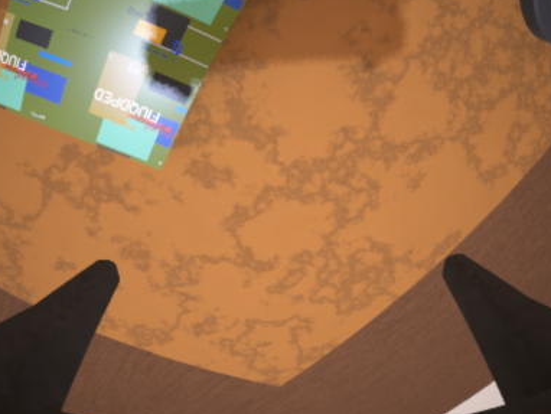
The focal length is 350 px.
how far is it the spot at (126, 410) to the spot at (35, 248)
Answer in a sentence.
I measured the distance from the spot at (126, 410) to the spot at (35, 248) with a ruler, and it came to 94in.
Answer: Measured in 3D, the distance from the spot at (126, 410) to the spot at (35, 248) is 94in.
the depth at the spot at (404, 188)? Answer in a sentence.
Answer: The spot at (404, 188) sits 11.7in from the camera.
